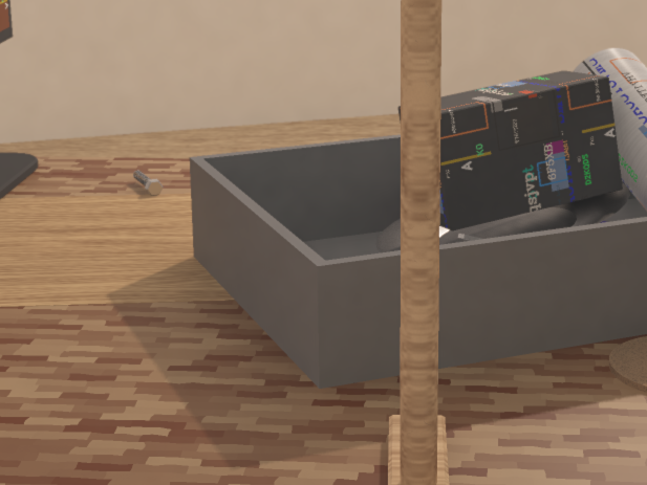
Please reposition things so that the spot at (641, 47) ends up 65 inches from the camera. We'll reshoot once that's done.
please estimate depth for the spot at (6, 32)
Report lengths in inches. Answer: 58.5 inches
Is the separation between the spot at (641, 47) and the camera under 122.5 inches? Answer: no
